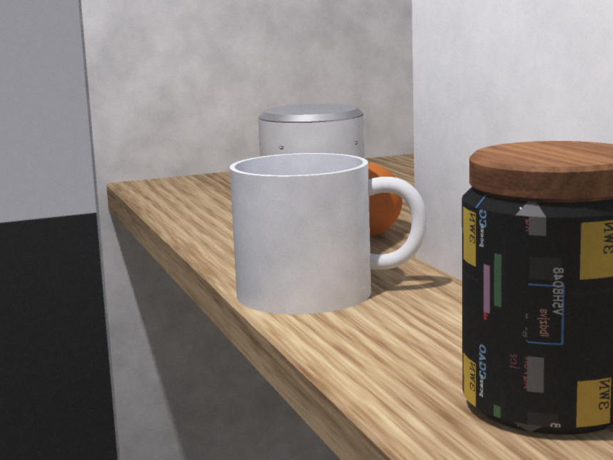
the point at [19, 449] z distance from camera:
94 inches.
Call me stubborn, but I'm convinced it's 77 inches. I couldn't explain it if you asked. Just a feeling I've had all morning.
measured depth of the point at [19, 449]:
94 inches.
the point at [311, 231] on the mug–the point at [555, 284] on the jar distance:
8 inches.
